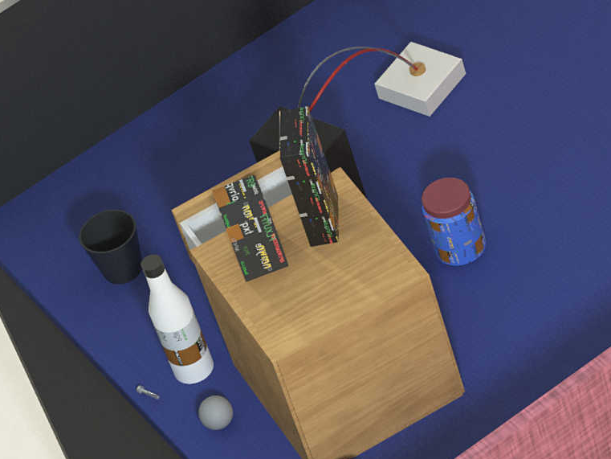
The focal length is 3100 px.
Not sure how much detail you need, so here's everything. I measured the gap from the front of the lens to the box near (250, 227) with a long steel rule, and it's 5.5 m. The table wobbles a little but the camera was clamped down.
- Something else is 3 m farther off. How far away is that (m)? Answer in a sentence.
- That would be 8.5 m.
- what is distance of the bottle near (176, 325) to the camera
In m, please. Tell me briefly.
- Depth: 5.78 m.
